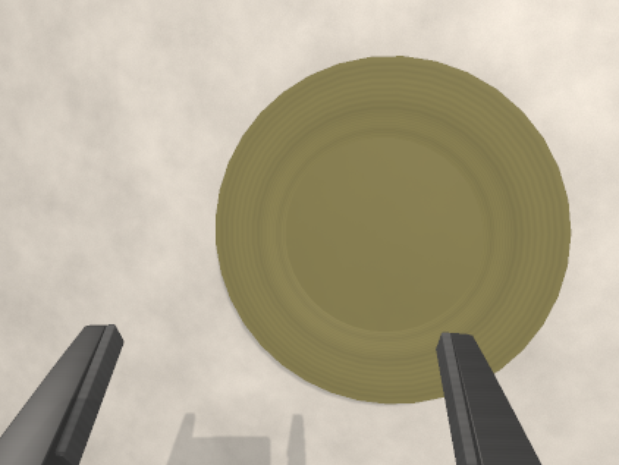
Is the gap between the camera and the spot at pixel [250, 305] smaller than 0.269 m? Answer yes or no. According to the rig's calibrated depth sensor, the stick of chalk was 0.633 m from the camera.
no

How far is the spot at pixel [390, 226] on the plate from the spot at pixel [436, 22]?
around 0.143 m

